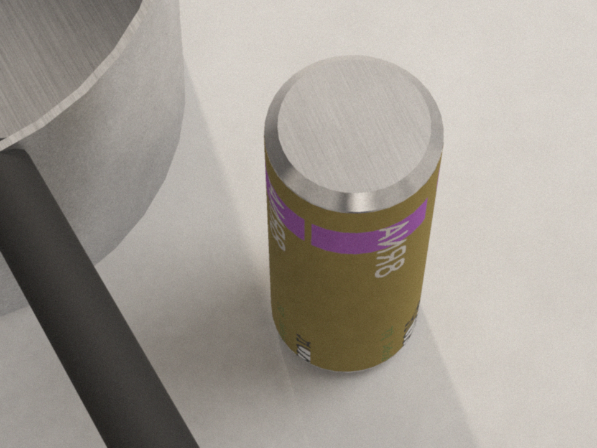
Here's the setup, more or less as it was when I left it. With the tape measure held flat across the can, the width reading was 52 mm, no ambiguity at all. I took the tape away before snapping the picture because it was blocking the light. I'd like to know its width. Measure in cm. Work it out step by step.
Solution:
Physical span = 5.2 cm (given)
So the width is 5.2 cm.
